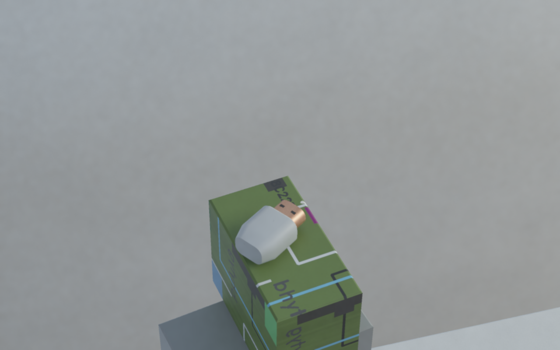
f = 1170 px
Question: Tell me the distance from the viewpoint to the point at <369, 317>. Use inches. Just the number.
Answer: 41.2

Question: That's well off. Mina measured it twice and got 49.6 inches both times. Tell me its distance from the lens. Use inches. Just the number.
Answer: 49.6

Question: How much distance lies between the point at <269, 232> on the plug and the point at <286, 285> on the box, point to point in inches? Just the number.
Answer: 1

